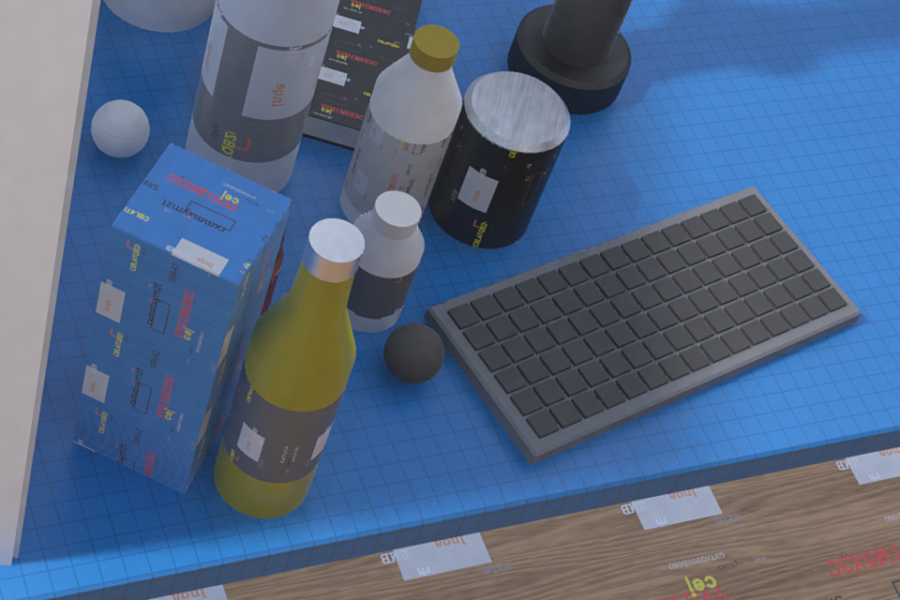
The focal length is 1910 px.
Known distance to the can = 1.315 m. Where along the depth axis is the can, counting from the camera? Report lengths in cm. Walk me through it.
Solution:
Distance from the camera = 131.5 cm (as stated)
No estimate is needed, so the answer is 131.5 cm.
